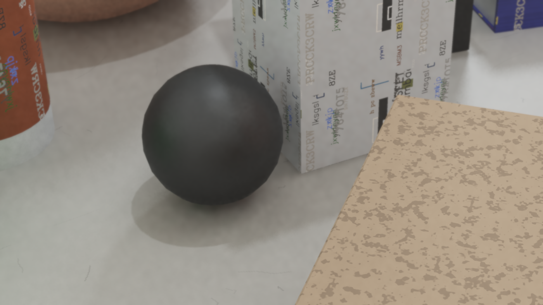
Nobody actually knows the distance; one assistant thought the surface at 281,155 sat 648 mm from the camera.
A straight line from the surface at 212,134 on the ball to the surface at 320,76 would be 57 mm long.
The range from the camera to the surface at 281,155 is 457 mm.
